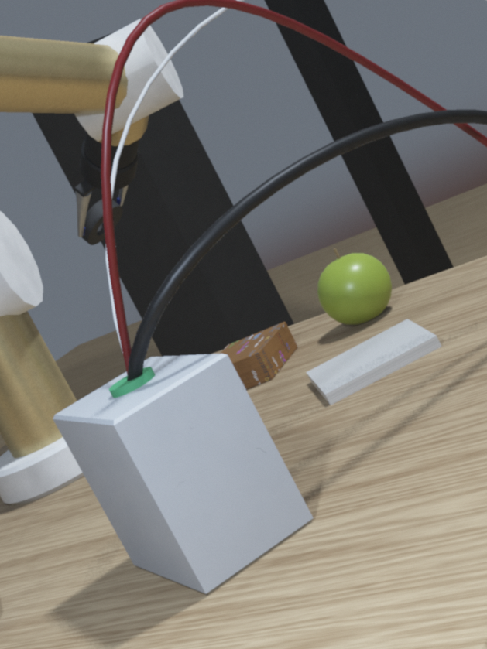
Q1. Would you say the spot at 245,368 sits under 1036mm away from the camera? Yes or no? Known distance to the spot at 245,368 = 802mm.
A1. Yes

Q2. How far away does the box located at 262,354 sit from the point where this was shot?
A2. 798mm

